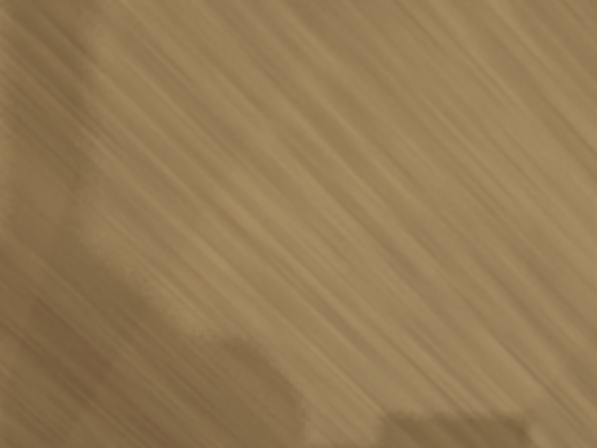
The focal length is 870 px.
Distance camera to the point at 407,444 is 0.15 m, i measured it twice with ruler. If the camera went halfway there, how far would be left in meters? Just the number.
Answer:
0.075
